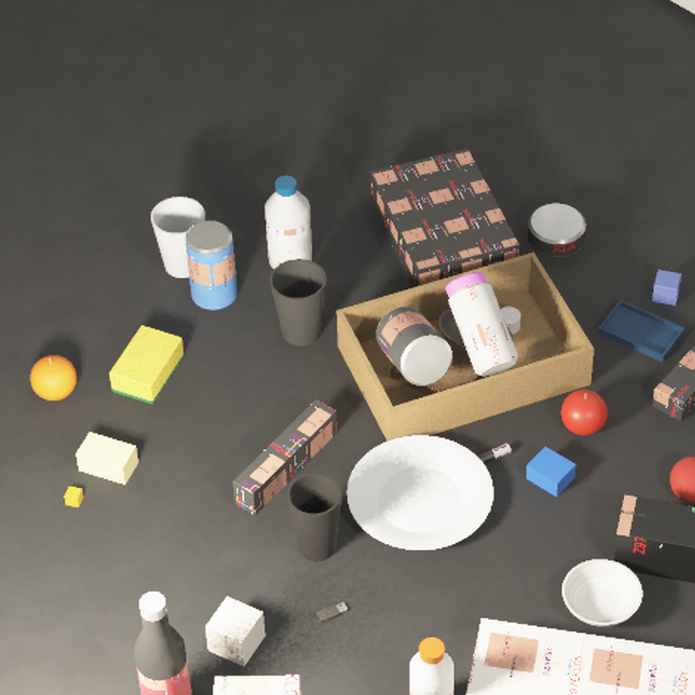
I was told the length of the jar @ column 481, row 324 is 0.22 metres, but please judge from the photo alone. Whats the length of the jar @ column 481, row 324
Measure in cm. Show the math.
Depth ≈ 299.1 cm
Edges: (463, 277), (500, 372)
Apparent size = √((500 − 463)² + (372 − 277)²) = 102 px
Focal length ≈ 2210 px
Actual size = depth × apparent size ÷ focal length = 299.1 × 102 ÷ 2210 = 13.8 cm
